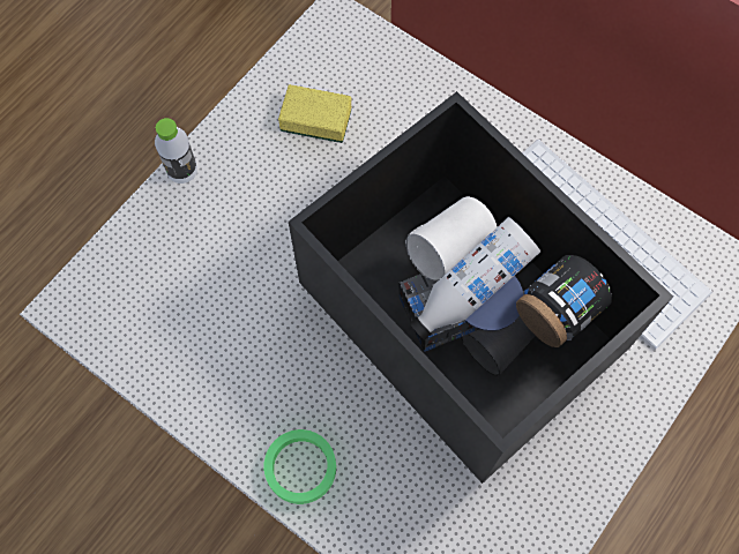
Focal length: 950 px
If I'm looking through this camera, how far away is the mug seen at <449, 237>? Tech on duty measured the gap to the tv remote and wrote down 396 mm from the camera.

1253 mm

